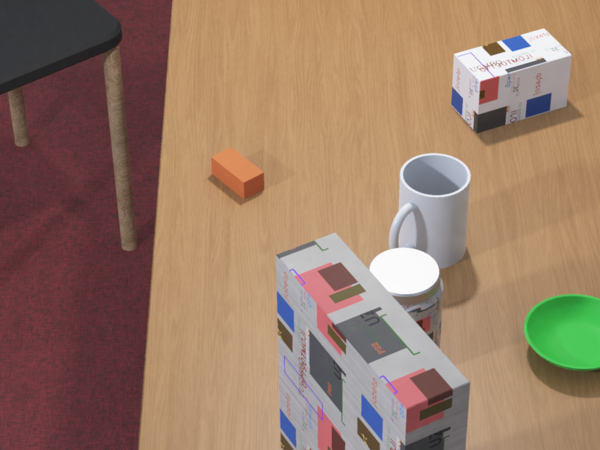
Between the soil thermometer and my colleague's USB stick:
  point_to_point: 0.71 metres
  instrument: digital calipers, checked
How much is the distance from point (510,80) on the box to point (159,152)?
Straight line: 1.38 metres.
